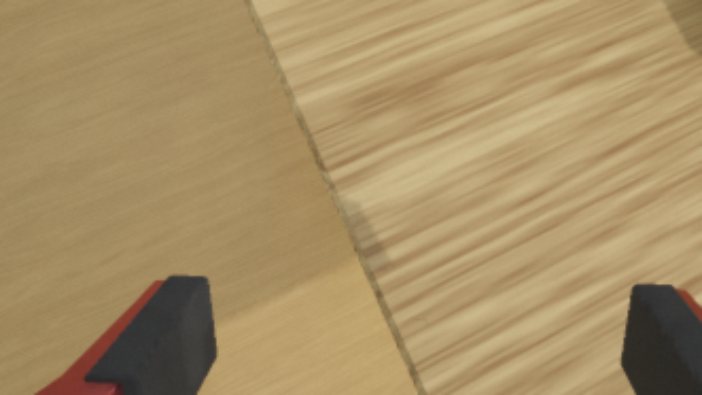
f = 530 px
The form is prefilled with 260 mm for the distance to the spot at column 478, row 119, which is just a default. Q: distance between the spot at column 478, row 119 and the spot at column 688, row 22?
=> ~99 mm
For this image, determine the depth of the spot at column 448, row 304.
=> I'd say 176 mm.
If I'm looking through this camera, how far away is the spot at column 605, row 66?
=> Estimated at 188 mm.
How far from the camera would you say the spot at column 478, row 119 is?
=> I'd say 186 mm.
